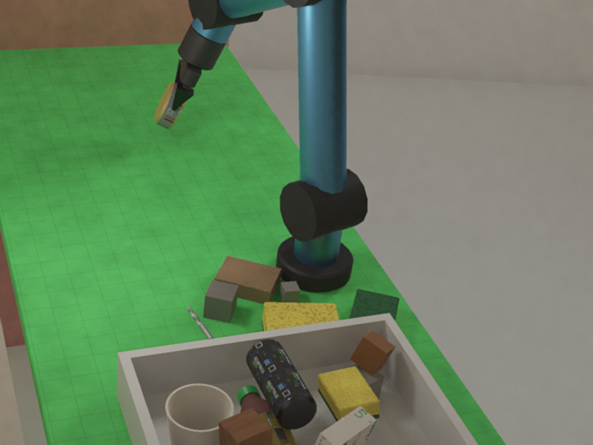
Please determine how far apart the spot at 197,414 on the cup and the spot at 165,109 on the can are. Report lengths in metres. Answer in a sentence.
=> The spot at 197,414 on the cup and the spot at 165,109 on the can are 0.73 meters apart.
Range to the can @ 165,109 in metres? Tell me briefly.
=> The camera is separated from the can @ 165,109 by 1.87 meters.
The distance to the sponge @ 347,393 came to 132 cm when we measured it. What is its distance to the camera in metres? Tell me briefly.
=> The camera is separated from the sponge @ 347,393 by 1.32 meters.
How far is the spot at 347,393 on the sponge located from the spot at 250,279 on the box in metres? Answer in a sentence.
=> Measured in 3D, the distance from the spot at 347,393 on the sponge to the spot at 250,279 on the box is 0.33 meters.
